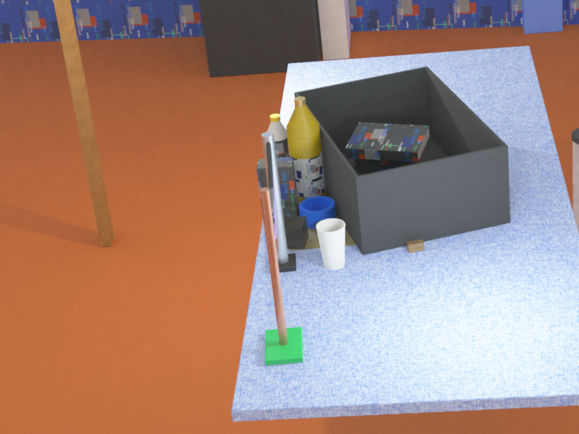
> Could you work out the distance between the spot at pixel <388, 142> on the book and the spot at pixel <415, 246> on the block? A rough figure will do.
roughly 40cm
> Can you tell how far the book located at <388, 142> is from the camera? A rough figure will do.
roughly 370cm
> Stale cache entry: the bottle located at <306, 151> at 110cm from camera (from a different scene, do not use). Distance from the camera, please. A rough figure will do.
roughly 360cm
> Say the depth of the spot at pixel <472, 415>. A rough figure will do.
roughly 391cm
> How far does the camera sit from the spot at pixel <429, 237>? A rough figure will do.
roughly 346cm
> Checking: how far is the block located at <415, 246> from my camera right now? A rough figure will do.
roughly 341cm
